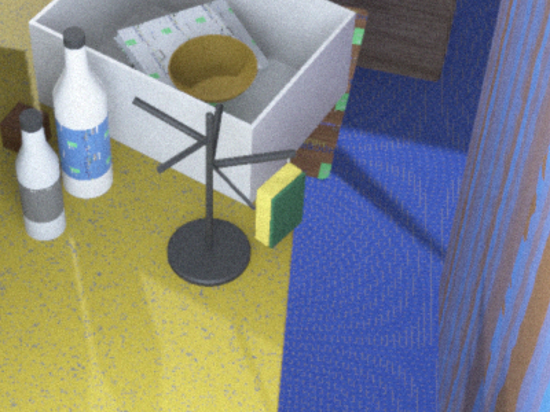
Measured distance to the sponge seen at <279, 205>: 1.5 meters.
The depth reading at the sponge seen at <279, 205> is 1.5 meters.
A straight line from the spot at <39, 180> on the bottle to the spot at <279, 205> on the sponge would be 0.28 meters long.
